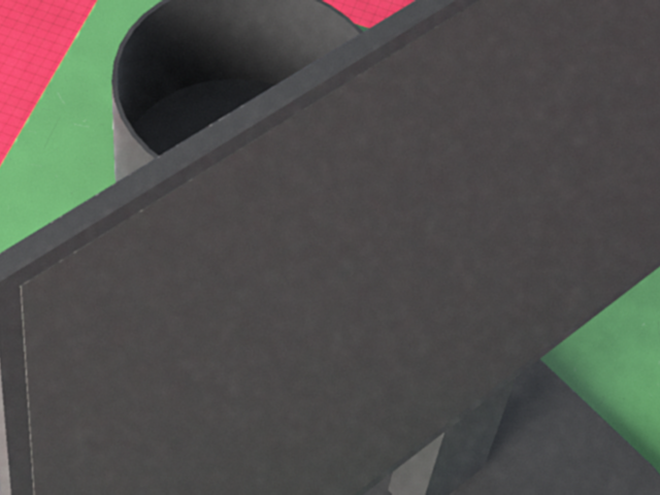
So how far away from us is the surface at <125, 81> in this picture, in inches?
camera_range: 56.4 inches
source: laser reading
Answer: 56.4 inches
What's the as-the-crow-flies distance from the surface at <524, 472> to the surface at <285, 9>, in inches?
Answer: 16.6 inches
